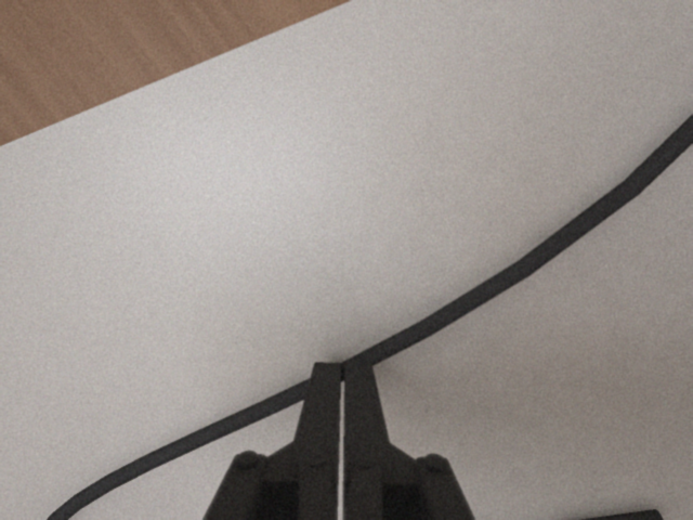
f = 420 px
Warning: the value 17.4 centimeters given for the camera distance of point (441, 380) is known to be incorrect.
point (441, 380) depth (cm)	15.1
